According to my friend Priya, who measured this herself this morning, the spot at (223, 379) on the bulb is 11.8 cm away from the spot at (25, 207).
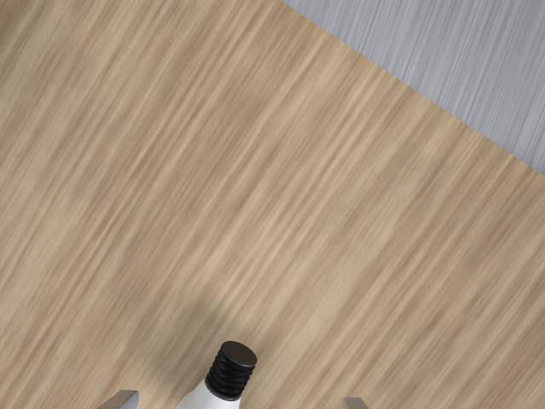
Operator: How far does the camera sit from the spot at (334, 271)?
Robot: 17.3 cm
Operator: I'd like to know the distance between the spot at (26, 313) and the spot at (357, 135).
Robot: 17.2 cm
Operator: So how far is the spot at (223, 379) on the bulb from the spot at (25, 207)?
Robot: 11.8 cm
